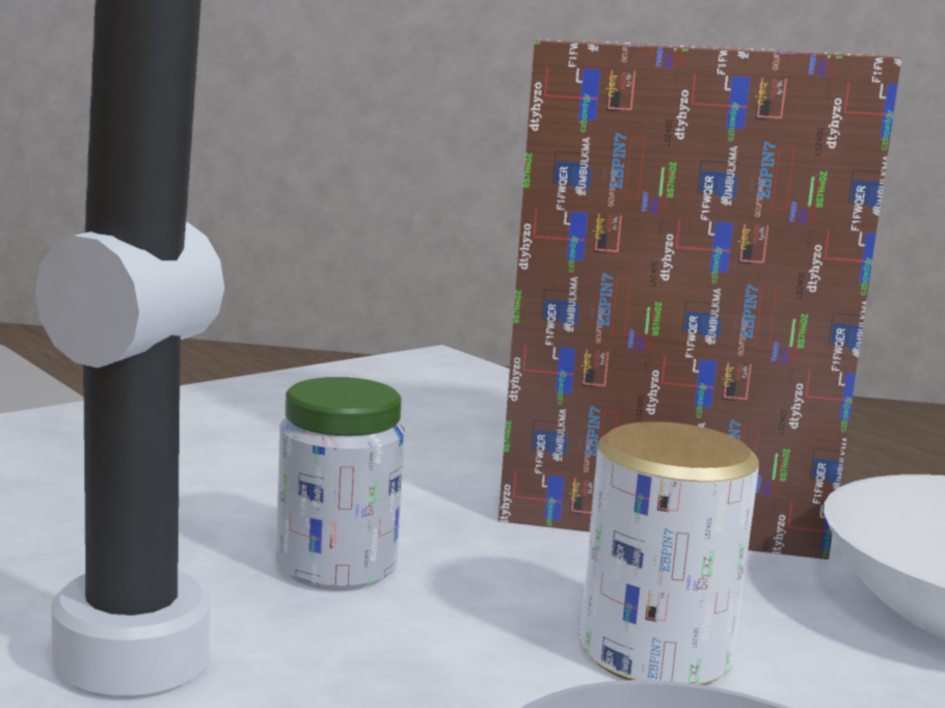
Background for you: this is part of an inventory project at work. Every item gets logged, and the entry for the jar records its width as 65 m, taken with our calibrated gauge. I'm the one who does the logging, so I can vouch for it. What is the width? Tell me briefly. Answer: I think there's been a mix-up: it looks like 65mm, not 65 m.
